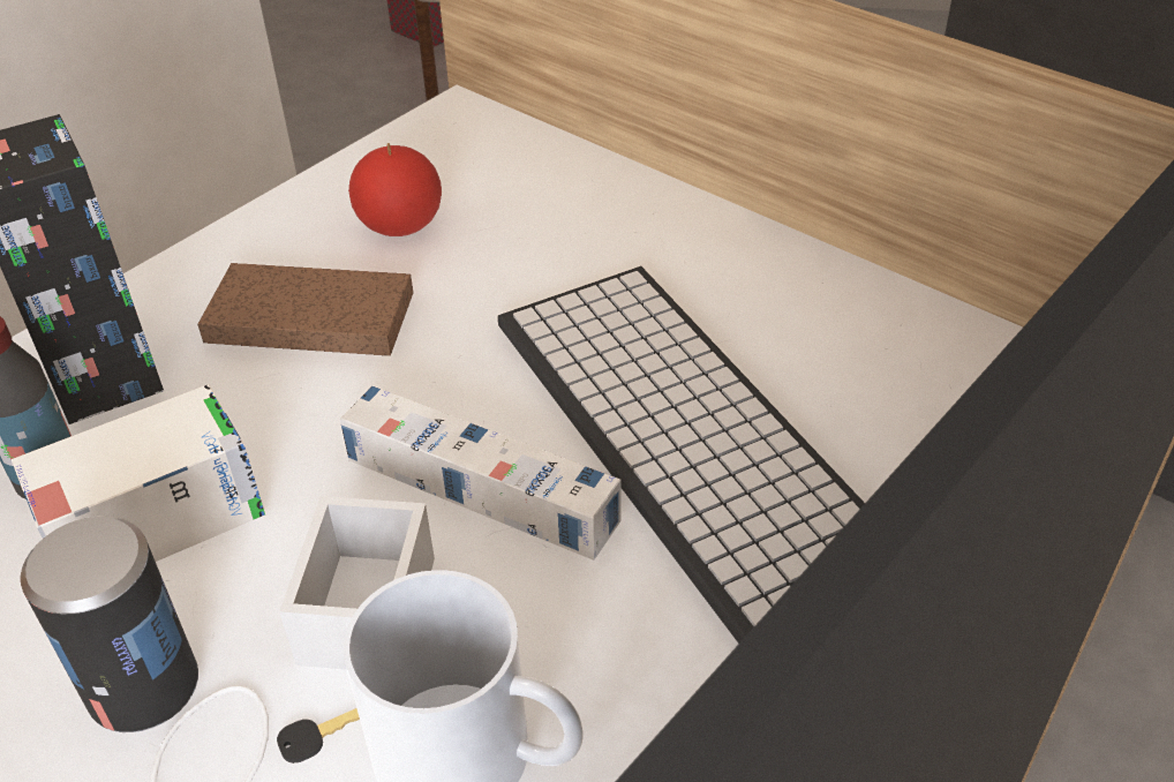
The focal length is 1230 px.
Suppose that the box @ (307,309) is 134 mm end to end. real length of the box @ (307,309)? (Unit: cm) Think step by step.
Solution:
Actual span: about 13.4 cm (from the question)
There's nothing to calculate: the length is 13.4 cm.
